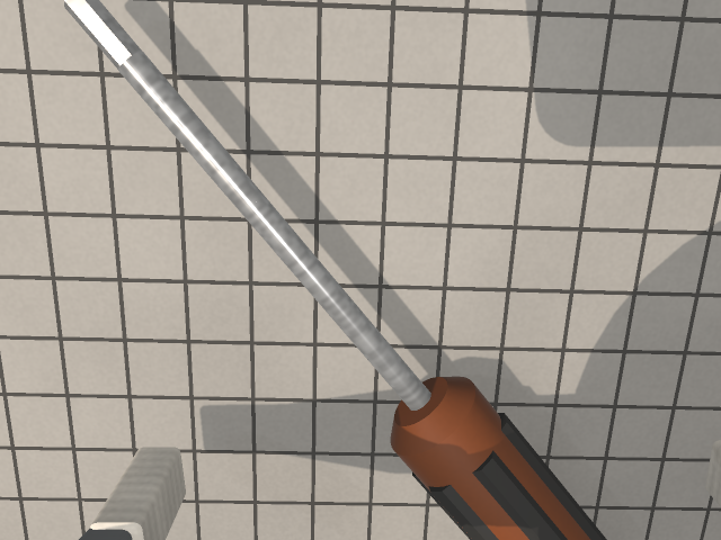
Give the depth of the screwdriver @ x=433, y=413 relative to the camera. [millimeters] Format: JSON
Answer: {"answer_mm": 89}
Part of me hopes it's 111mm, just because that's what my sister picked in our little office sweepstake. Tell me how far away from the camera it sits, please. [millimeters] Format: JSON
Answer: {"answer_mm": 89}
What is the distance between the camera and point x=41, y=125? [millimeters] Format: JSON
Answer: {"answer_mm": 89}
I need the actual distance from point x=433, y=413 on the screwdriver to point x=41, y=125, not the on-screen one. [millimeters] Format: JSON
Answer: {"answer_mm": 72}
